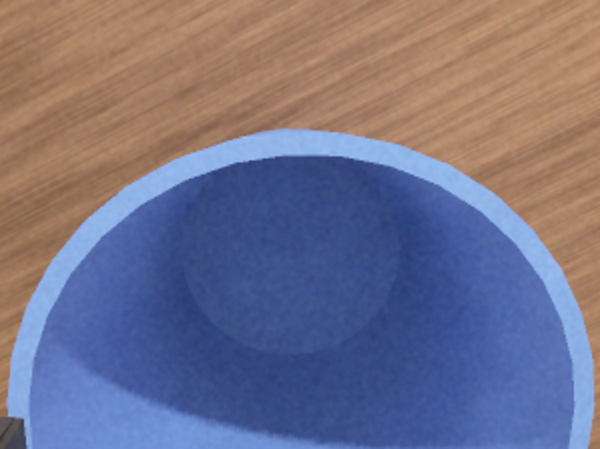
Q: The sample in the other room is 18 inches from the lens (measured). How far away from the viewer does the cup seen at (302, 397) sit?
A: Approx. 8 inches.
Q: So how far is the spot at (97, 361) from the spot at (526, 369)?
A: Approx. 3 inches.
